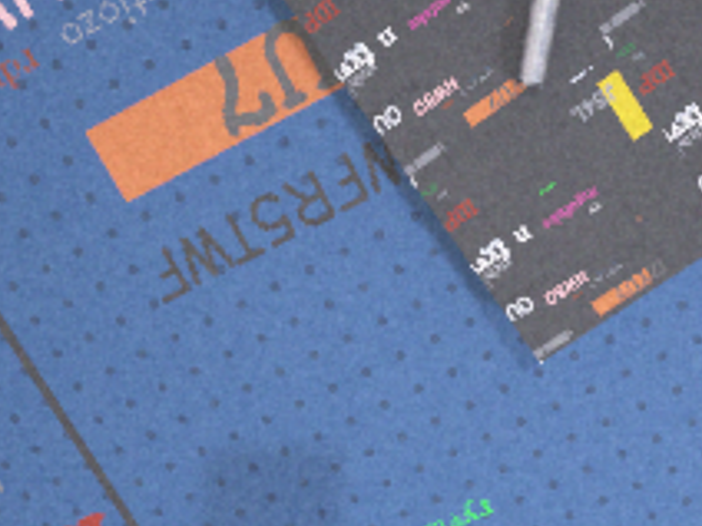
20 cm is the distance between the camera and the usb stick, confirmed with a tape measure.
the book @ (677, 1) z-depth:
25 cm
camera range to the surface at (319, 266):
30 cm
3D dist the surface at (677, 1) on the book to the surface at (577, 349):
11 cm
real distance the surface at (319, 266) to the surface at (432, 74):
7 cm
